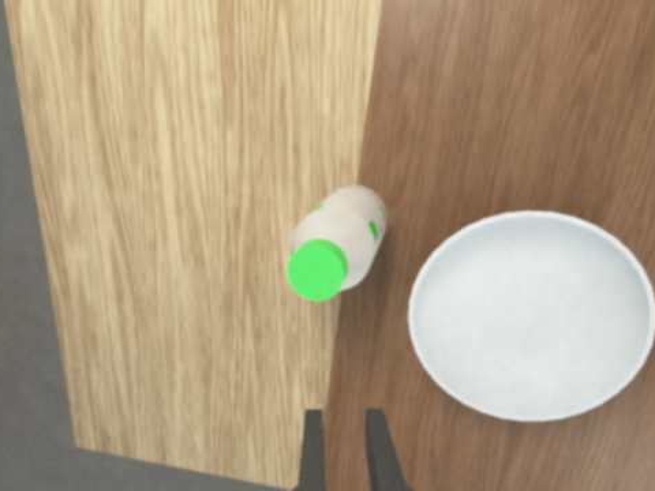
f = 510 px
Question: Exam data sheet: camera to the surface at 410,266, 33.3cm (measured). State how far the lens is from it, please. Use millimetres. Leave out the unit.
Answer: 333

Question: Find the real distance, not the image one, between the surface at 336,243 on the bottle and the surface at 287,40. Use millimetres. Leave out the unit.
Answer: 145

